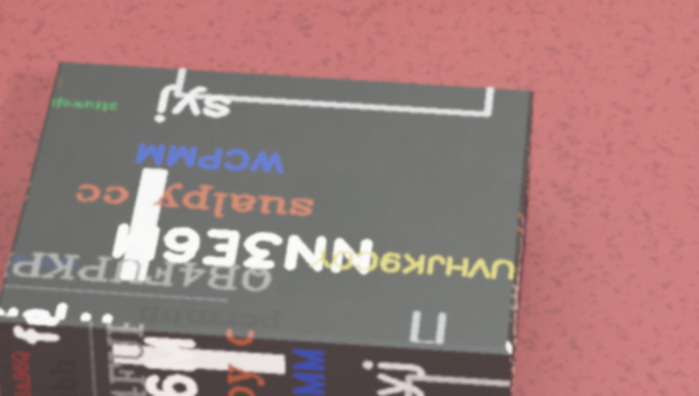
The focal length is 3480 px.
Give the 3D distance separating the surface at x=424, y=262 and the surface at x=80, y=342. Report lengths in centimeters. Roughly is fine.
6 cm
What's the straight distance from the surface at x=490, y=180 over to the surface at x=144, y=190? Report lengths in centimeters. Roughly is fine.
6 cm
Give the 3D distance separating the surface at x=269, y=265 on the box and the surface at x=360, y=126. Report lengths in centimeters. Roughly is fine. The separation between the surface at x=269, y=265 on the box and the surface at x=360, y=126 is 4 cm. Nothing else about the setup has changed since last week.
4 cm
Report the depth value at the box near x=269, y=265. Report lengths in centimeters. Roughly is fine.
59 cm
